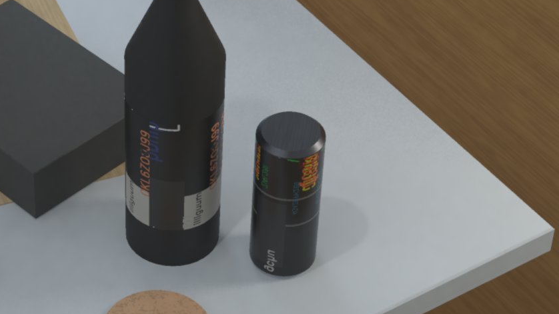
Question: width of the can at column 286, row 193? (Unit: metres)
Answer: Approx. 0.05 meters

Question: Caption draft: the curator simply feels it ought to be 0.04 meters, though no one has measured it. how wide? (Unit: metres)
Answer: Approx. 0.05 meters

